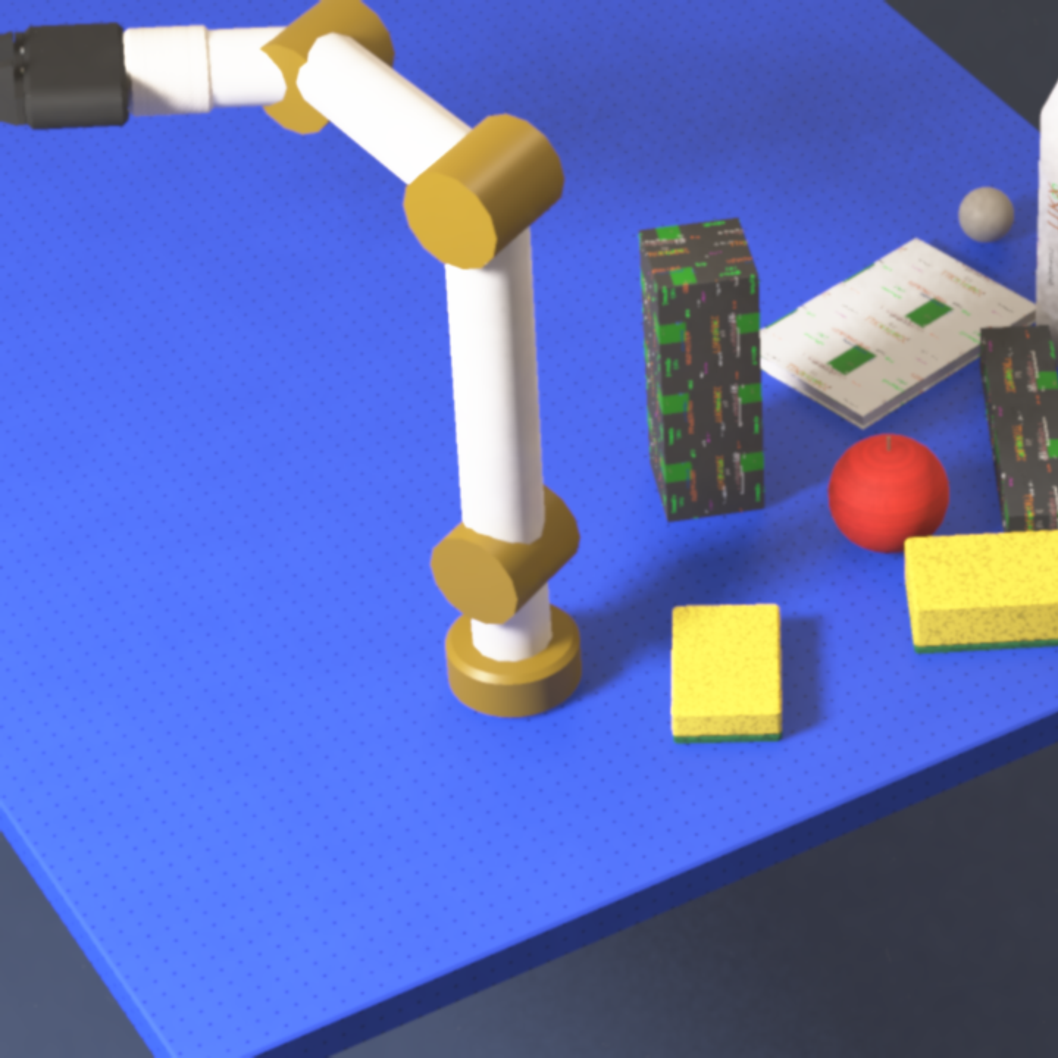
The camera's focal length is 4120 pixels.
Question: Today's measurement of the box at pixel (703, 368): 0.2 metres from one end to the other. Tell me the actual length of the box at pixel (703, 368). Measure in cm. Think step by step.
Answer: Physical span = 20.0 cm (from the question)
There's nothing to calculate: the length is 20.0 cm.
